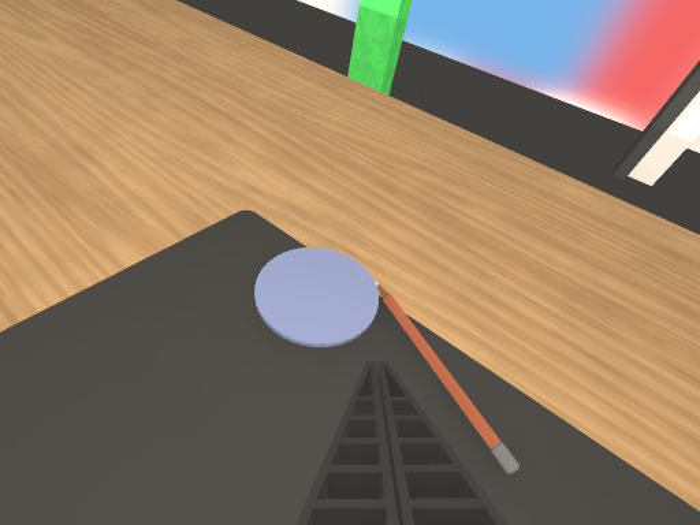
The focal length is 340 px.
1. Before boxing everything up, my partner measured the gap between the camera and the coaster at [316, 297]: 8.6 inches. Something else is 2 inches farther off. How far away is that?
Going by the figure you gave, it's 10.6 inches.
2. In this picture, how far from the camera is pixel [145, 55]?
The camera is 18 inches from pixel [145, 55].
